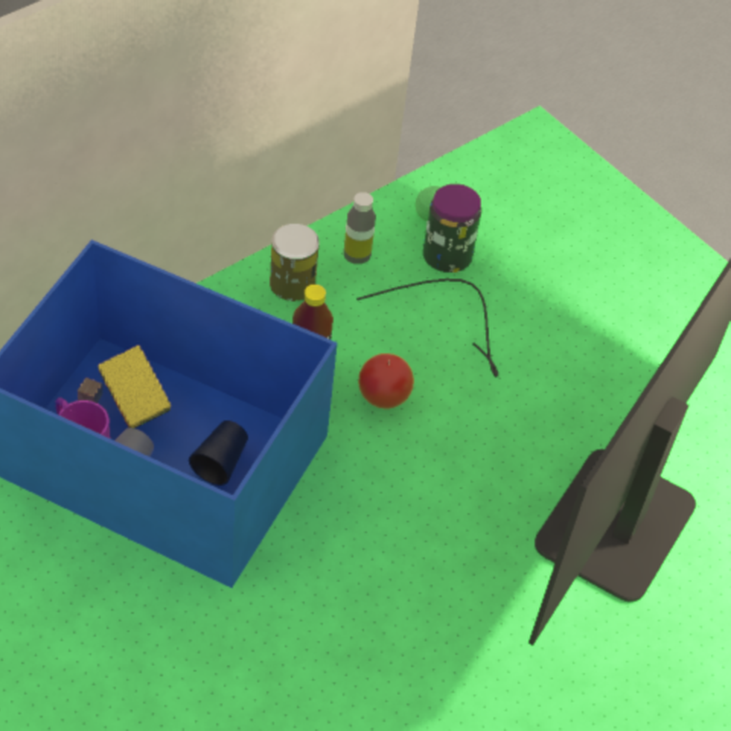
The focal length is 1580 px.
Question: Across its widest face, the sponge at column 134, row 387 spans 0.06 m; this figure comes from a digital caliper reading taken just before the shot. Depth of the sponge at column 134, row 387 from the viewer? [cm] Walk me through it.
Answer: Actual span = 6.0 cm, as given
Edge pixels: (113, 398), (155, 376)
Span in pixels = √((155 − 113)² + (398 − 376)²) = 47 px
Depth = focal length × actual span ÷ span in pixels = 1580 × 6.0 ÷ 47 = 201.7 cm
